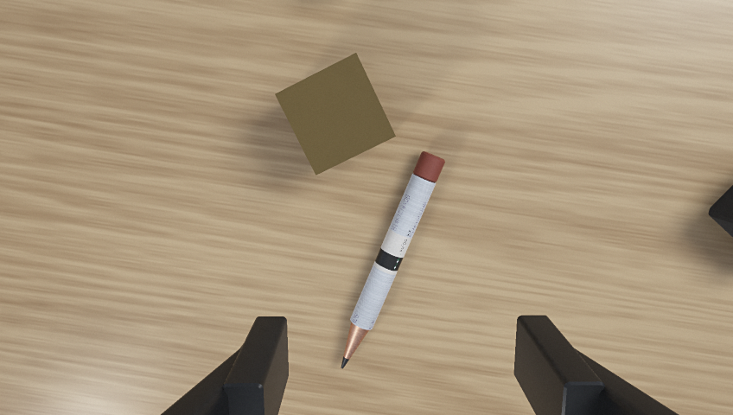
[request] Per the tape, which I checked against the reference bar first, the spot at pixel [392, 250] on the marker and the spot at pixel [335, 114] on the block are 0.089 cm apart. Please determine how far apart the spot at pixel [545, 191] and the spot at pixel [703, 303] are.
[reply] 0.12 meters
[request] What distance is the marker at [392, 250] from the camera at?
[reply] 0.31 meters
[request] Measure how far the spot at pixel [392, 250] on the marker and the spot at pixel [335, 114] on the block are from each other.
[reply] That 0.089 cm doesn't fit this picture. I'd estimate 0.089 meters.
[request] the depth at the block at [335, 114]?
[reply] 0.267 meters
